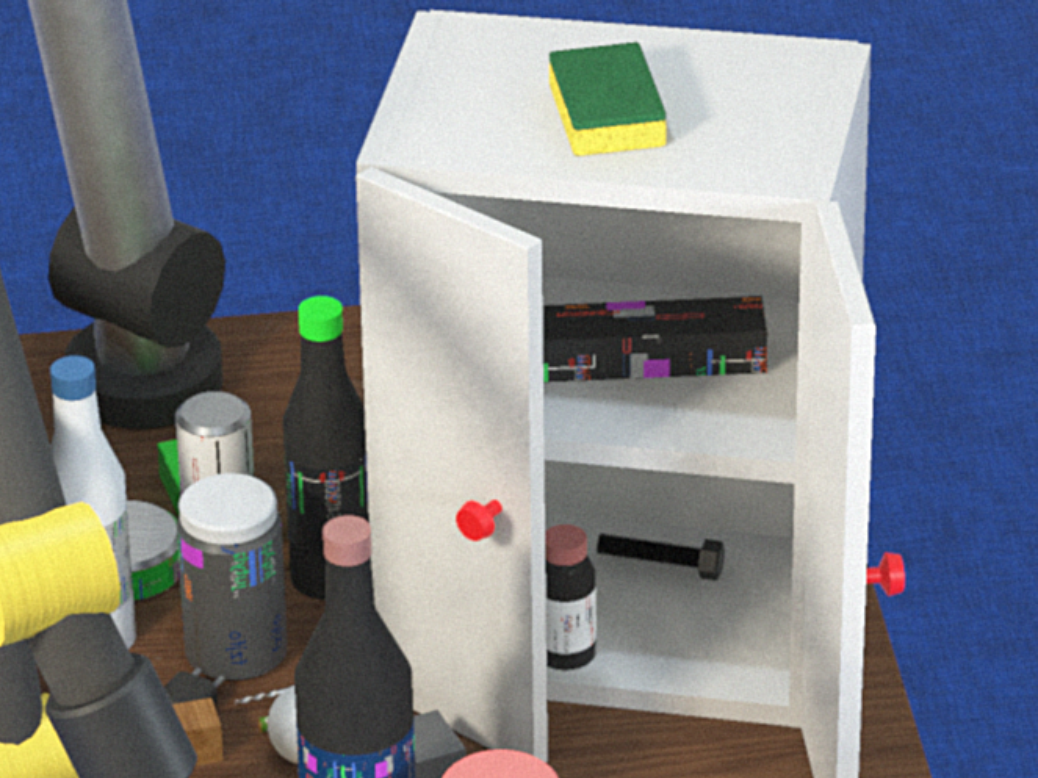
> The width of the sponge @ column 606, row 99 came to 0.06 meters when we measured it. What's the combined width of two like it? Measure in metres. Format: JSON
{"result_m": 0.12}
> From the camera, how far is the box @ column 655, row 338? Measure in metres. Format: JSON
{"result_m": 3.06}
